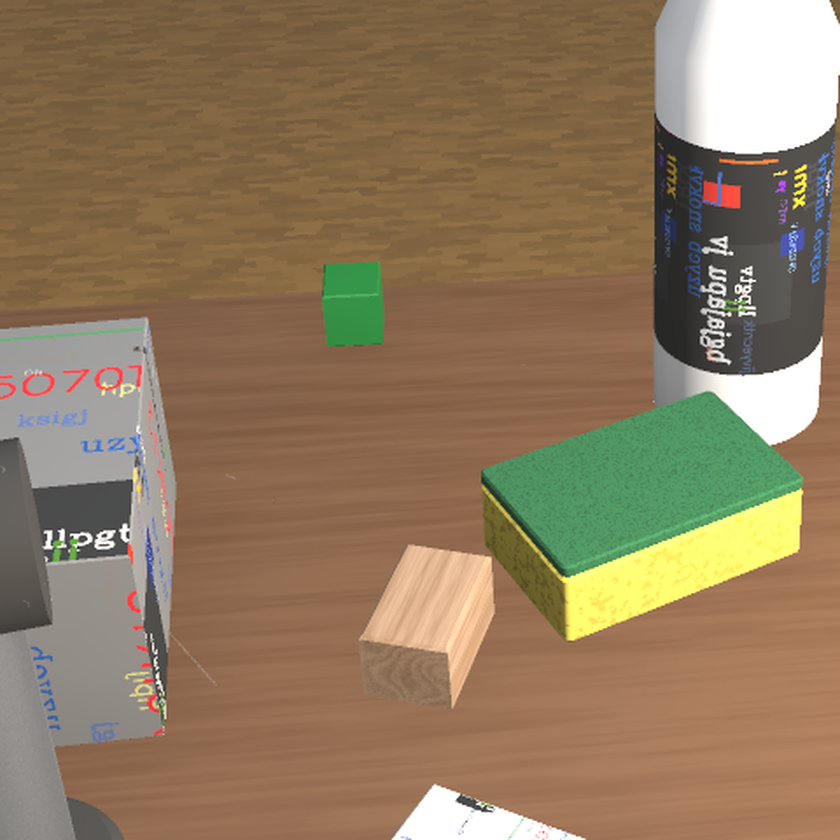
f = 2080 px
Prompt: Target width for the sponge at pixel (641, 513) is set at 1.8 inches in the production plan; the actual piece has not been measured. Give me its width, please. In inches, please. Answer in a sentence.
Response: I'd estimate 3.2 inches.

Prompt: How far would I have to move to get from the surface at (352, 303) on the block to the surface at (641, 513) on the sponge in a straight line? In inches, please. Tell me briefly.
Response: About 8.8 inches, straight-line.

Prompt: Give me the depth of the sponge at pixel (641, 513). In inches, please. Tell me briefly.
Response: About 32.6 inches.

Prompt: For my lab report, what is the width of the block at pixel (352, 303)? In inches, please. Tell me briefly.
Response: 1.1 inches, roughly.

